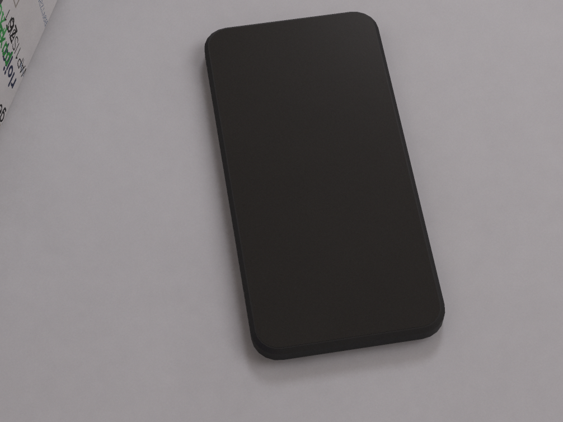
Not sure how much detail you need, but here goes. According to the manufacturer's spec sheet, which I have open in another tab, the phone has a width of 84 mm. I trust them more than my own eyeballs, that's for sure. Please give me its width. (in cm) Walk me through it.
Actual size = 8.4 cm (your figure)
Answer: 8.4 cm
